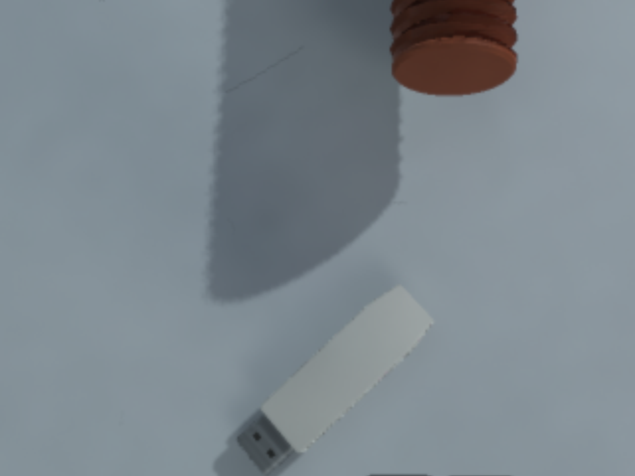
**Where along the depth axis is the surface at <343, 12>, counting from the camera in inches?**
approx. 5.3 in

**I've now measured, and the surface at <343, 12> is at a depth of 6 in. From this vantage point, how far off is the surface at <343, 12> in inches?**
6 in

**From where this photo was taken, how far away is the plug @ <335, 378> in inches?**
approx. 5.2 in

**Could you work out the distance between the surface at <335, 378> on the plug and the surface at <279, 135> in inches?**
approx. 2.1 in

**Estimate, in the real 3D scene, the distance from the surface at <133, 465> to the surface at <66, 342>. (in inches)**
approx. 1.2 in

